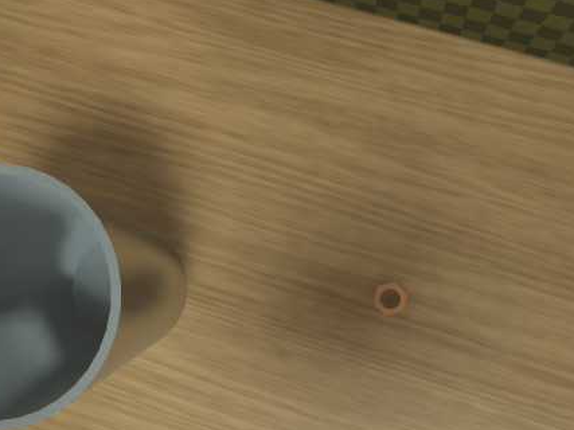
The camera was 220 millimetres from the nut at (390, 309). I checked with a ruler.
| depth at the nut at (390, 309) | 220 millimetres |
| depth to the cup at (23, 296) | 221 millimetres |
